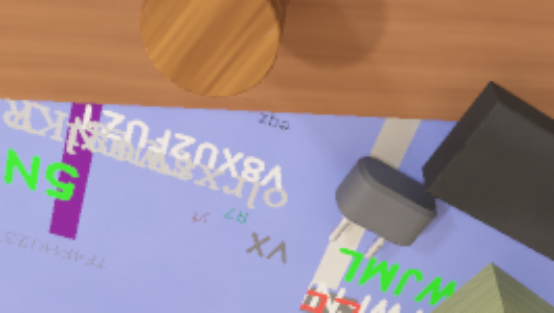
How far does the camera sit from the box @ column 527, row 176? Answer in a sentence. The camera is 0.279 m from the box @ column 527, row 176.
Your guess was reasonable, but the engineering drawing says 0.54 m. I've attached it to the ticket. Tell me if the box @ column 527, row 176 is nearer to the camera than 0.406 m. No
